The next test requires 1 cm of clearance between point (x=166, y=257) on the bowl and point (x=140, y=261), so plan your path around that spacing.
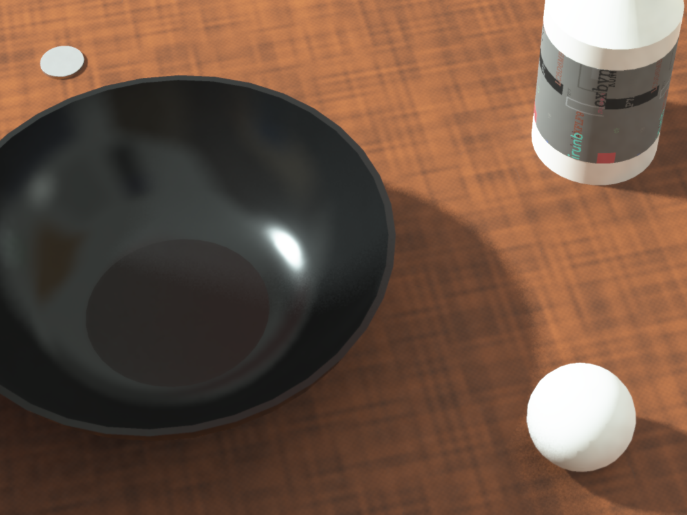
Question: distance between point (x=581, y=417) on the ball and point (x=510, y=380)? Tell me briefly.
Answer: Roughly 6.3 cm in a straight line.

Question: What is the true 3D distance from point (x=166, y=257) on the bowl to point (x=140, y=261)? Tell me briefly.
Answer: About 1.2 cm apart.

